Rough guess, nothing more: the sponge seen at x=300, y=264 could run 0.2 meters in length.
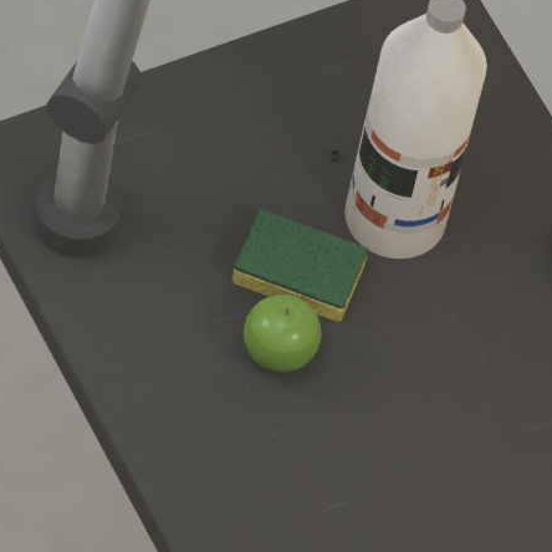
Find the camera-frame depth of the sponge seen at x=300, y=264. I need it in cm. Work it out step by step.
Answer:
Real size ≈ 10.0 cm
Opposite edges: (243, 244), (354, 285)
Size in the image = √((354 - 243)² + (285 - 244)²) = 118 px
Focal length ≈ 4840 px
Distance = focal length × real size / size in the image = 4840 × 10.0 / 118 = 410.2 cm
